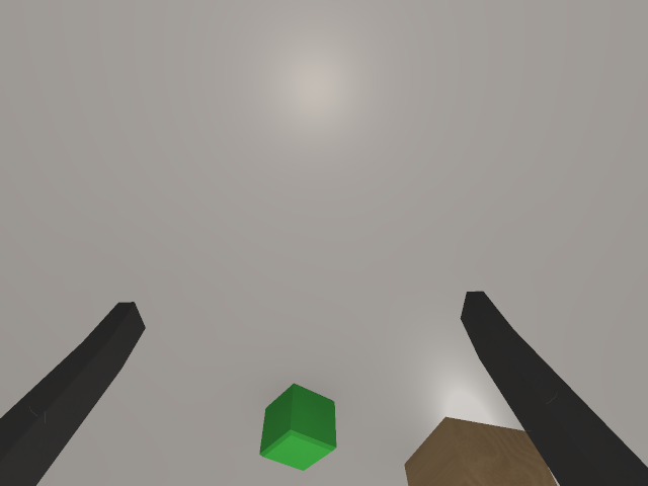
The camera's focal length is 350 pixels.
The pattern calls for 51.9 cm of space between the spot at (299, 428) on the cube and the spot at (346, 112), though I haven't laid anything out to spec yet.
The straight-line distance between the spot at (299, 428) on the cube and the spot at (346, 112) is 12 cm.
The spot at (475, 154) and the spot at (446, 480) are 14.8 cm apart.
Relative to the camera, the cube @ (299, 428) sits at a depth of 14 cm.
